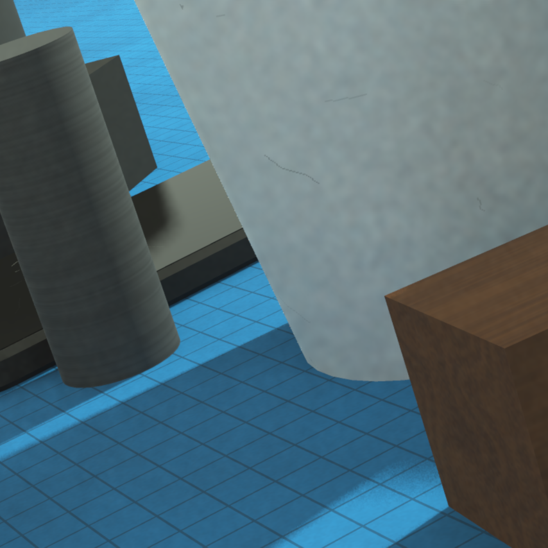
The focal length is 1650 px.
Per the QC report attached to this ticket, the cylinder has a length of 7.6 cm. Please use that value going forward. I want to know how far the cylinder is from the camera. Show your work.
True size ≈ 7.6 cm (from the question)
Endpoints: (7, 42), (127, 377)
Size in the image = sqrt((127 - 7)^2 + (377 - 42)^2) = 356 px
Distance from the camera = focal length * true size / size in the image = 1650 * 7.6 / 356 = 35.2 cm
